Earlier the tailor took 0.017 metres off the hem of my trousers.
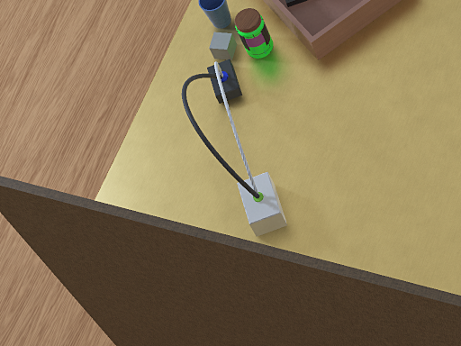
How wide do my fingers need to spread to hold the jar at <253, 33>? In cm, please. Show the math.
Distance from the camera ~ 340.6 cm
Opposite edges: (240, 38), (266, 27)
Size in pixels = sqrt((266 - 240)**2 + (38 - 27)**2) = 28 px
Focal length ~ 1450 px
Physical size = distance from the camera * size in pixels / focal length = 340.6 * 28 / 1450 = 6.6 cm
